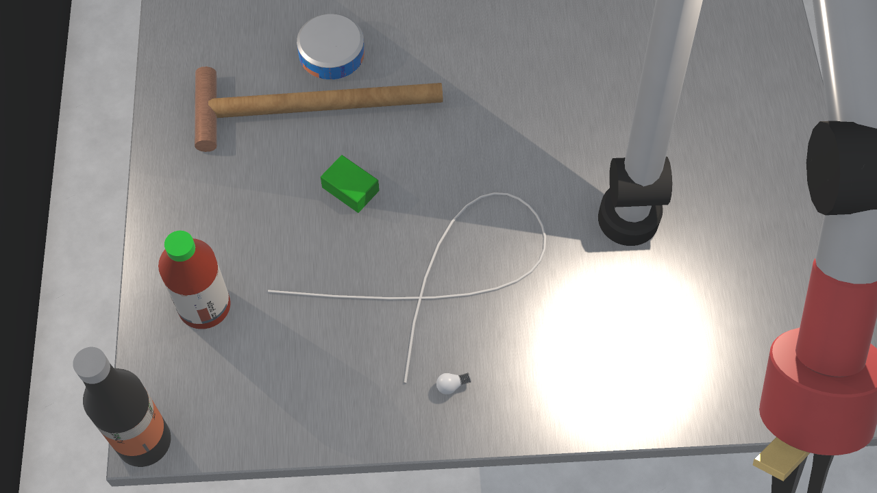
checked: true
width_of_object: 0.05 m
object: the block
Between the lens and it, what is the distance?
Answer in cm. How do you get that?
Physical size = 5.0 cm (from the question)
Opposite edges: (328, 168), (371, 199)
Apparent size = √((371 − 328)² + (199 − 168)²) = 53 px
Focal length ≈ 1180 px
Depth = focal length × physical size ÷ apparent size = 1180 × 5.0 ÷ 53 = 111.3 cm
